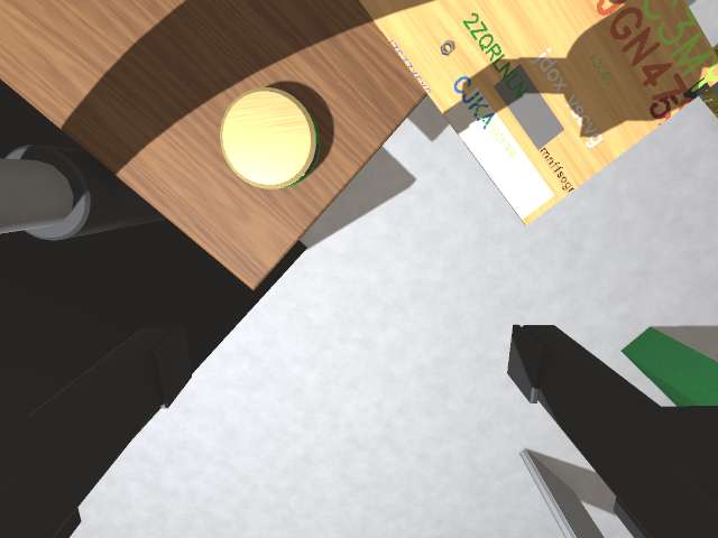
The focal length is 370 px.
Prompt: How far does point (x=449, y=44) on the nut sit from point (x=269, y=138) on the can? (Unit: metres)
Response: 0.18 m

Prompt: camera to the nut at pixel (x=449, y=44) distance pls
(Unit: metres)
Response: 0.32 m

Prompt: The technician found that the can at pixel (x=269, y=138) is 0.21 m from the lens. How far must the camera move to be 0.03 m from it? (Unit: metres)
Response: 0.18 m

